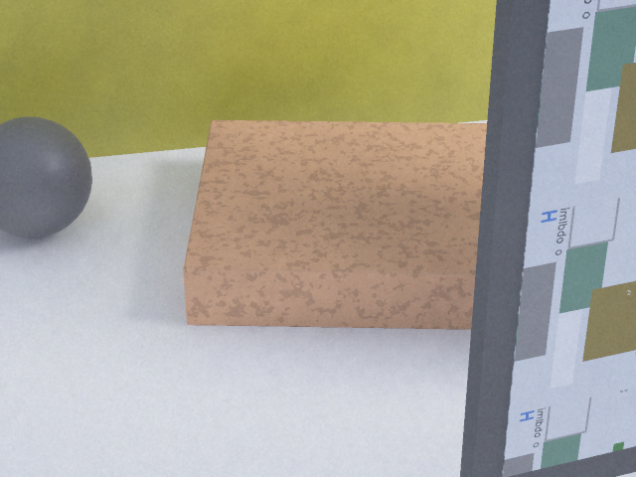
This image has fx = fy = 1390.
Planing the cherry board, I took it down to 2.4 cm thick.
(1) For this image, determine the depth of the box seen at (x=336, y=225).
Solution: about 61.2 cm
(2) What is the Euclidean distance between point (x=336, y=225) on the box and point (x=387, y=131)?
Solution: about 8.7 cm
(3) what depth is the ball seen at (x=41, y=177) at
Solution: about 62.3 cm
